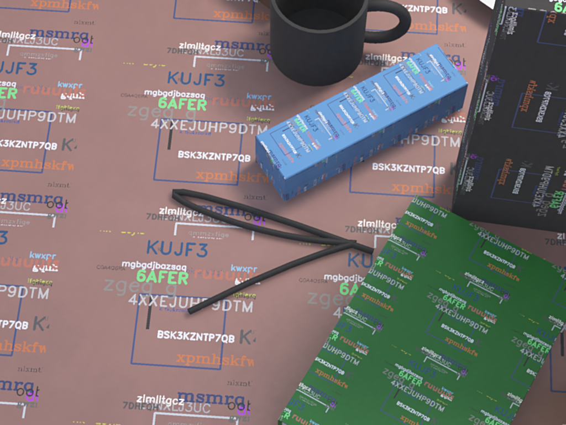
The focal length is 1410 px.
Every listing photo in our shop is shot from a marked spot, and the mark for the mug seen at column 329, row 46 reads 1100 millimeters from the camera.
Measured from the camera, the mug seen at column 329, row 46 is 1100 millimeters away.
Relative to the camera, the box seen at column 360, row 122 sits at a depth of 1091 millimeters.
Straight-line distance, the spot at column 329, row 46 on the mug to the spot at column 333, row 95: 57 millimeters.
